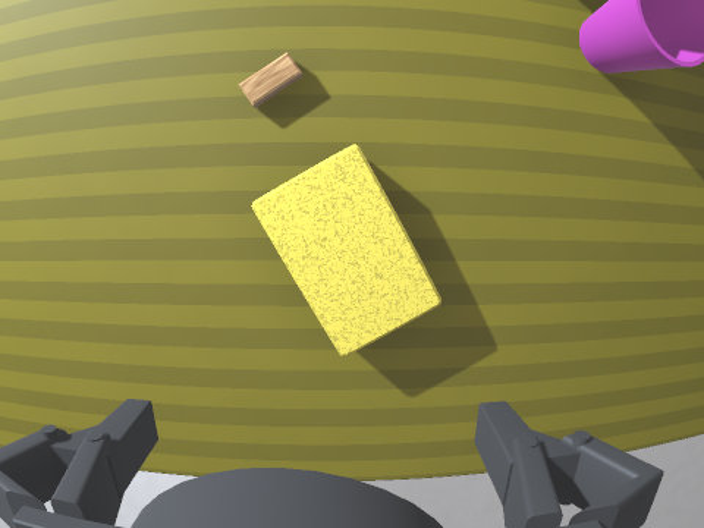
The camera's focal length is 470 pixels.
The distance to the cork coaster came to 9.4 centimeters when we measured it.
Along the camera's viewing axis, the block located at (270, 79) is 28 centimeters out.
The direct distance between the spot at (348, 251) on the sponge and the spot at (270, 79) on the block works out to 12 centimeters.
